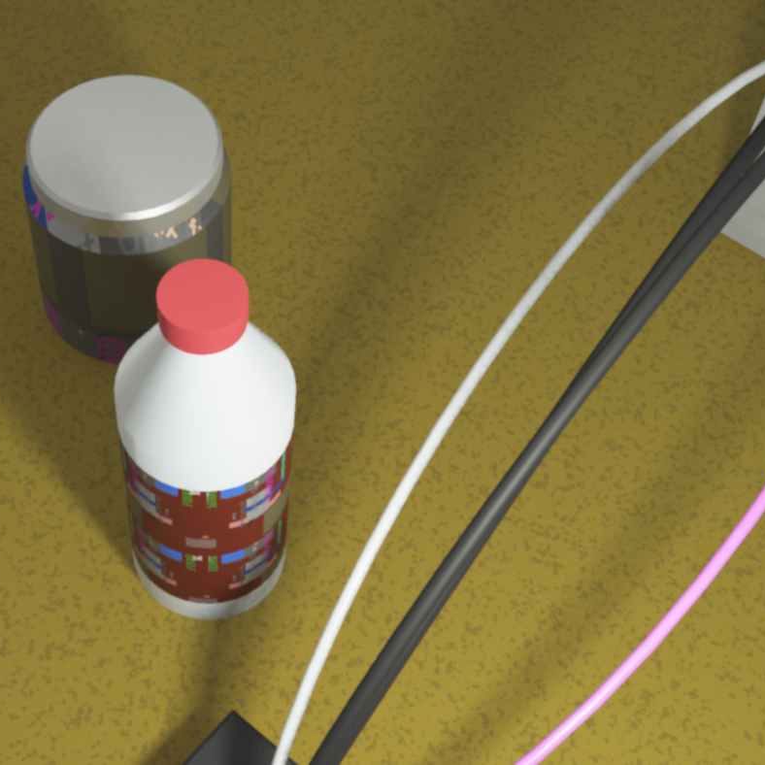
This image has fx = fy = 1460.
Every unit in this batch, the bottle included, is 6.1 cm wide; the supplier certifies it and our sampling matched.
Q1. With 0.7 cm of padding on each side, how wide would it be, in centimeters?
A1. 7.5

